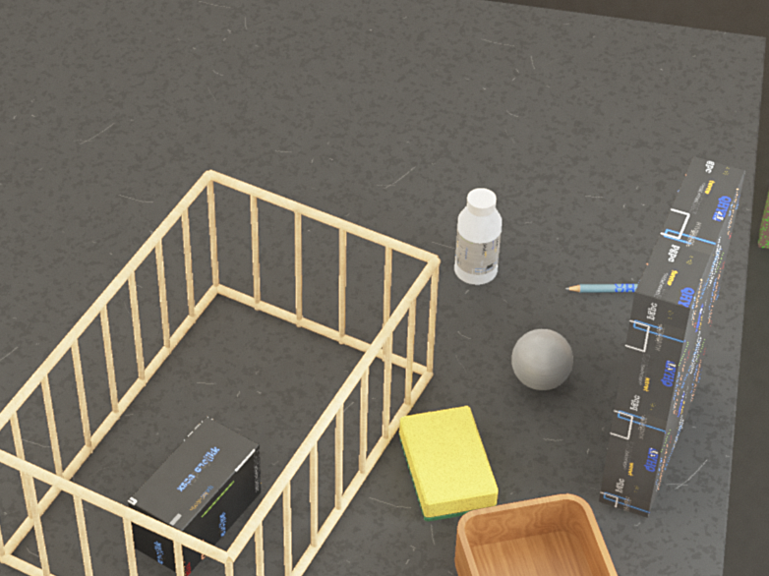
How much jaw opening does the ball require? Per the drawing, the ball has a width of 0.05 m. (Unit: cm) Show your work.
True size = 5.0 cm (given)
So the width is 5.0 cm.
